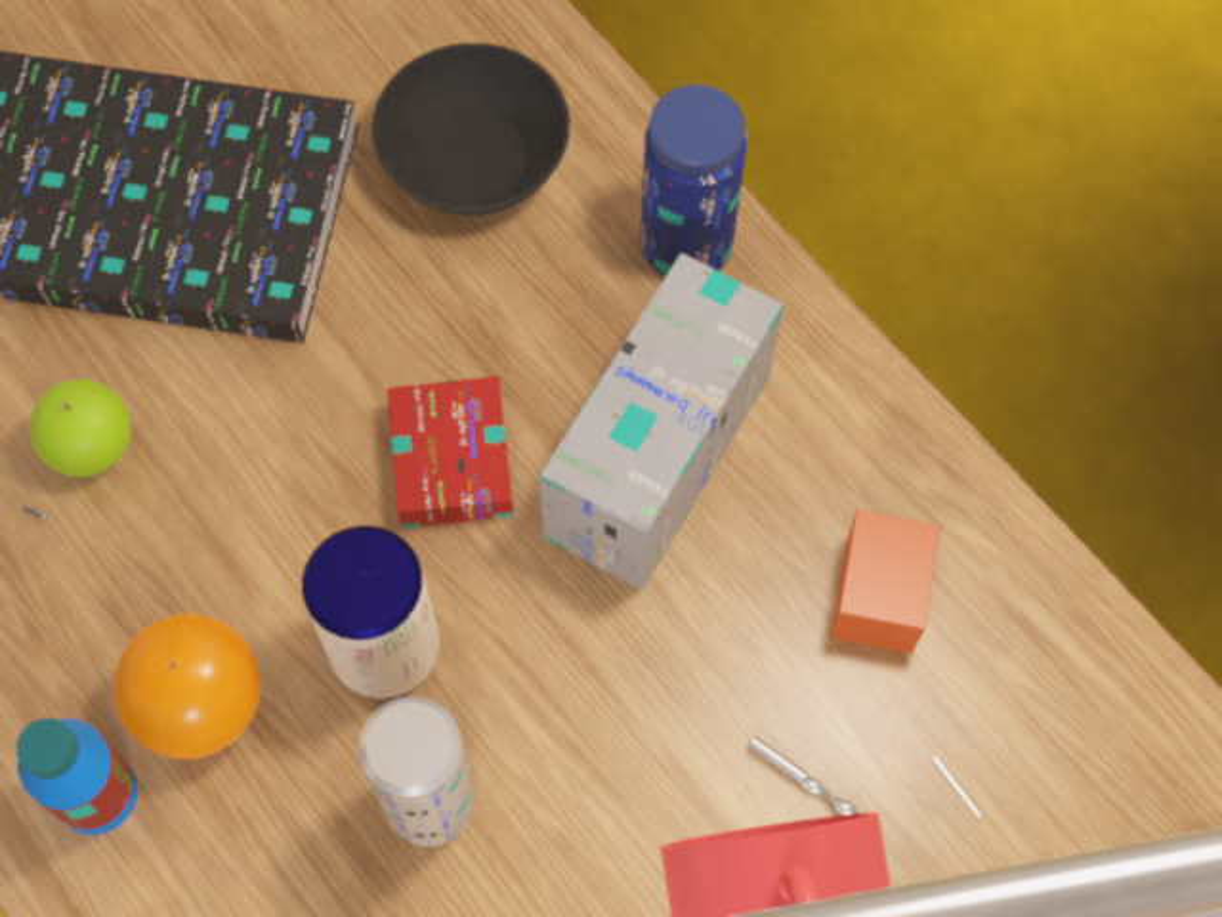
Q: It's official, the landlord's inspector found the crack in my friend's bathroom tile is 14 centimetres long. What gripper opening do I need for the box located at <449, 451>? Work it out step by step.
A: Depth ~ 115.0 cm
Opposite edges: (393, 458), (505, 446)
Apparent size = sqrt((505 - 393)**2 + (458 - 446)**2) = 113 px
Focal length ~ 1880 px
Actual size = depth * apparent size / focal length = 115.0 * 113 / 1880 = 6.9 cm
